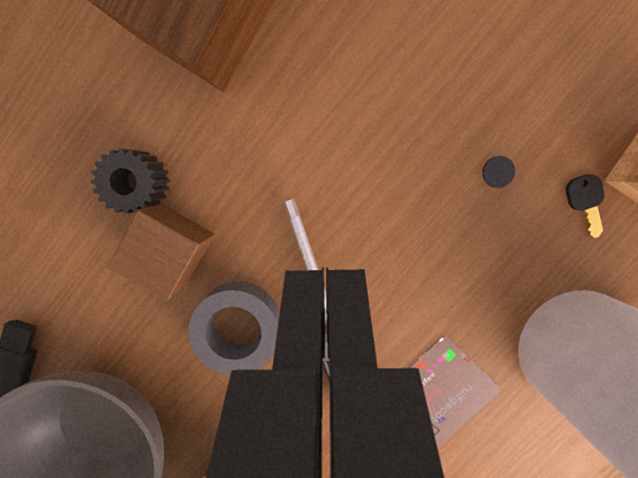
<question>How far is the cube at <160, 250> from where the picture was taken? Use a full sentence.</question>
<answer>The depth of the cube at <160, 250> is 0.207 m.</answer>
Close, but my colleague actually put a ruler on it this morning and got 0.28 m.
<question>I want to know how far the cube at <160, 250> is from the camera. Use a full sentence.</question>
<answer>The cube at <160, 250> is at a depth of 0.28 m.</answer>
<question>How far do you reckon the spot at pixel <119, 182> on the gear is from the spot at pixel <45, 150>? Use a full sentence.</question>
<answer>The straight-line distance between the spot at pixel <119, 182> on the gear and the spot at pixel <45, 150> is 0.068 m.</answer>
